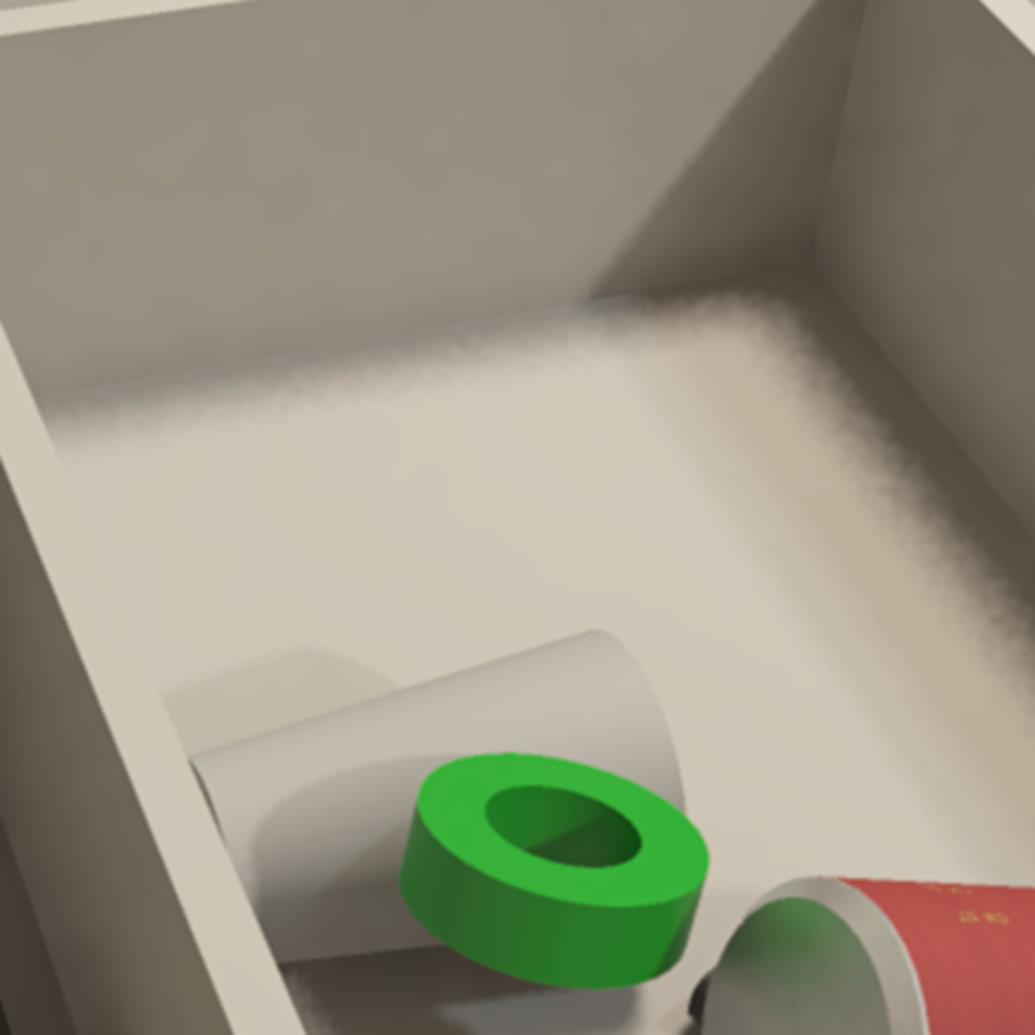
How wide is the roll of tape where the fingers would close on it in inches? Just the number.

2.2

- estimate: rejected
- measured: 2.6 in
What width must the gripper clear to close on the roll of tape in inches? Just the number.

2.6

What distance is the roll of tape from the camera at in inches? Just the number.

24.2

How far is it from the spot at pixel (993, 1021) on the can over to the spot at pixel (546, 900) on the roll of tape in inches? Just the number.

3.8

